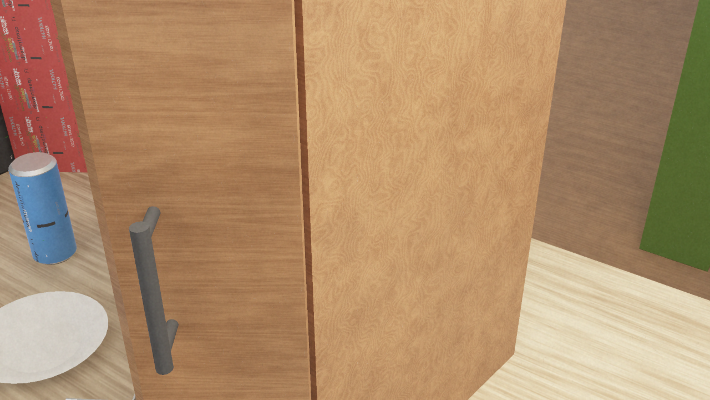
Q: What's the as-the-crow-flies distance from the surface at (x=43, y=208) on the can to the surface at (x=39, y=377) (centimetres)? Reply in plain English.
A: The distance from the surface at (x=43, y=208) on the can to the surface at (x=39, y=377) is 22.2 cm.
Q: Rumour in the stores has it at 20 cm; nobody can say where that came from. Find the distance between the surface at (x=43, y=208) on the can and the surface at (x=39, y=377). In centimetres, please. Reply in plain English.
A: The surface at (x=43, y=208) on the can and the surface at (x=39, y=377) are 22.2 cm apart.
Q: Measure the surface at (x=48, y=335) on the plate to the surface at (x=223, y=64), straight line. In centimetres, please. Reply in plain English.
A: Straight-line distance, the surface at (x=48, y=335) on the plate to the surface at (x=223, y=64): 56.5 cm.
